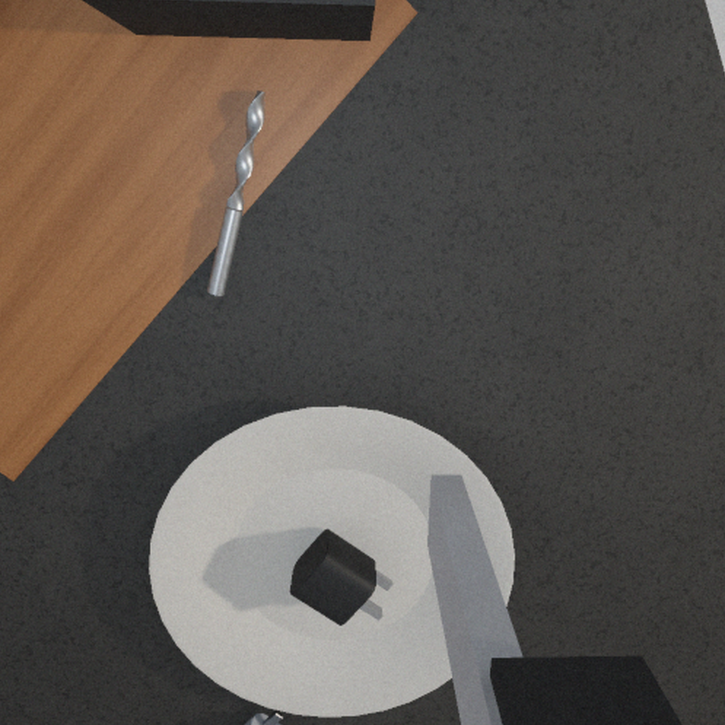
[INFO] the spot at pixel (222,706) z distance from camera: 448 mm
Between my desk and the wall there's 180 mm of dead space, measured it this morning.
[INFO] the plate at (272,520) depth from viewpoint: 399 mm
